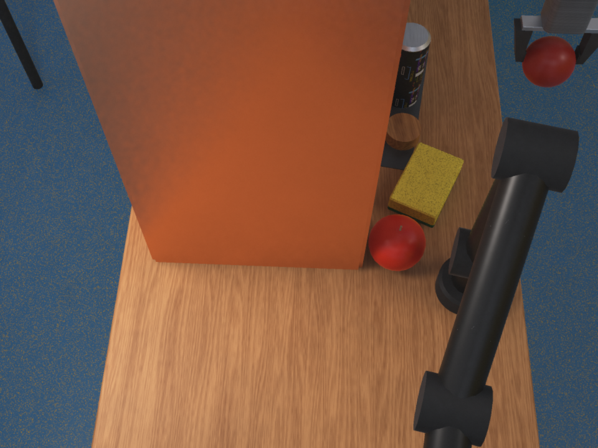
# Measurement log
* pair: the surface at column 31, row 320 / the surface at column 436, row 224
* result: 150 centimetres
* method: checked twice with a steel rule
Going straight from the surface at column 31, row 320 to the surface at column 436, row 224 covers 150 centimetres.
